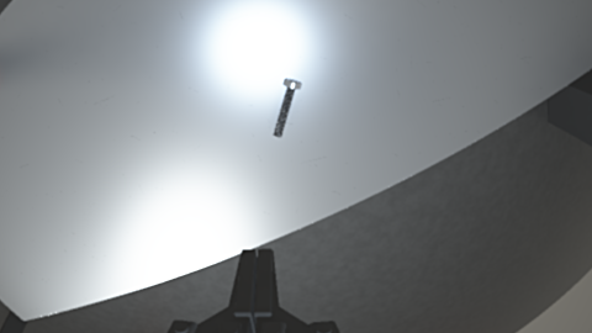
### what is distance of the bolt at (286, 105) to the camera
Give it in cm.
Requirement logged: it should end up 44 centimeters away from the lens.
The camera is 35.2 centimeters from the bolt at (286, 105).

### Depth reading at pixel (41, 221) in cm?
That's 38.7 centimeters.

